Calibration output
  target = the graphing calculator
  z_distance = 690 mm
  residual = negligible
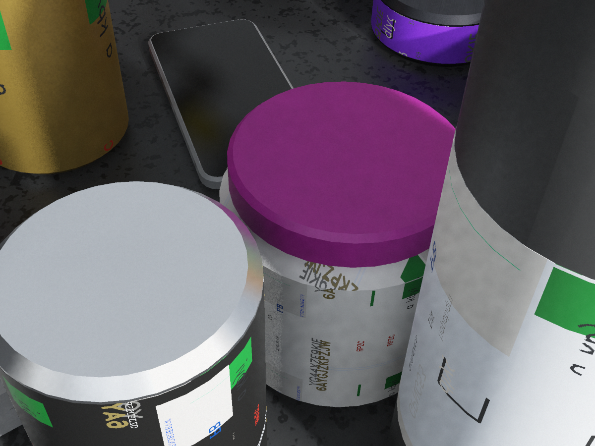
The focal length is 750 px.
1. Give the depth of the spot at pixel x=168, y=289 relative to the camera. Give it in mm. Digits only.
188
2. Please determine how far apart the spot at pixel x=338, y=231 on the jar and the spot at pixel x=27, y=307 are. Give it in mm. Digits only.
90
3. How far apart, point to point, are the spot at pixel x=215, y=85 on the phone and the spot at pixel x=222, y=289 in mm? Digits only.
252
